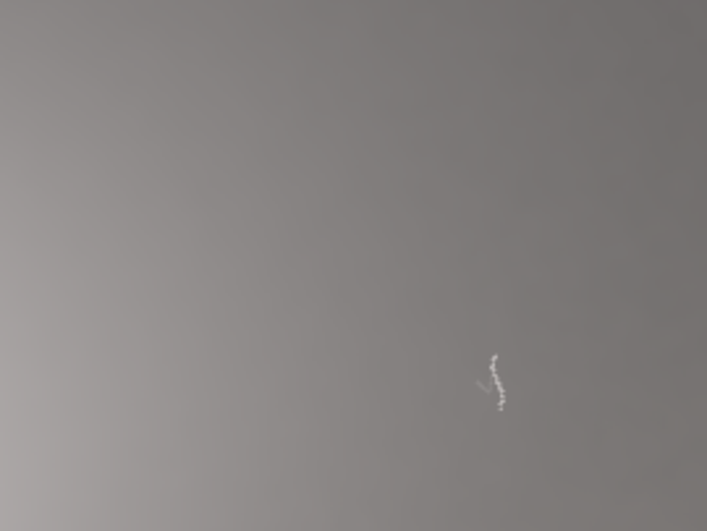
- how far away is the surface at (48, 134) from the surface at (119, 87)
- Approx. 0.7 inches.
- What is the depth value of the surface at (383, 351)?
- Approx. 9.7 inches.
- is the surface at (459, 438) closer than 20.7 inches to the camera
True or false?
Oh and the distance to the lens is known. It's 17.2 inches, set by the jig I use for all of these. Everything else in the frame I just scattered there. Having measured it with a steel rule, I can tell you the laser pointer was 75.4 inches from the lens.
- True.
